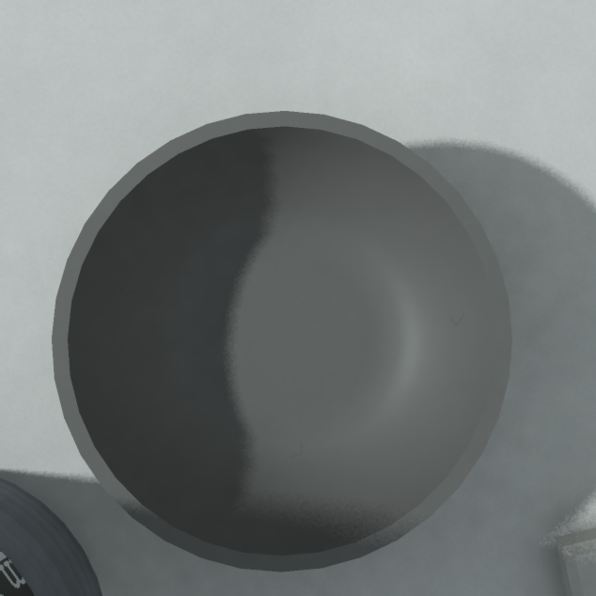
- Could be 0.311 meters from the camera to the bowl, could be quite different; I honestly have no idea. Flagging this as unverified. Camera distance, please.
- 0.263 meters
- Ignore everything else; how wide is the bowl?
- 0.087 meters
